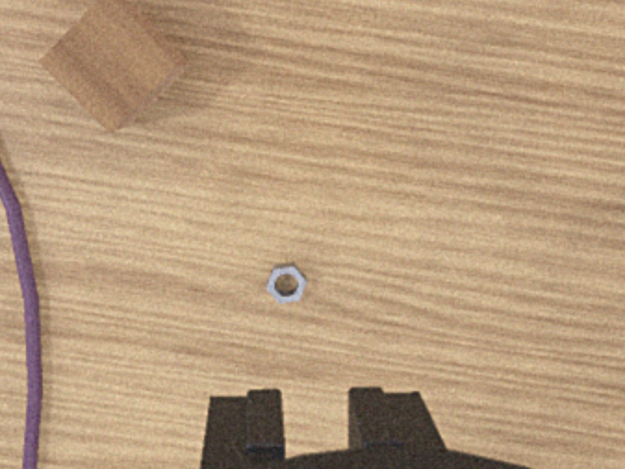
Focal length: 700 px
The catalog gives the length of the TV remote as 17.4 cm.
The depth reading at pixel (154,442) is 27.4 cm.
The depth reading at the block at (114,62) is 21 cm.
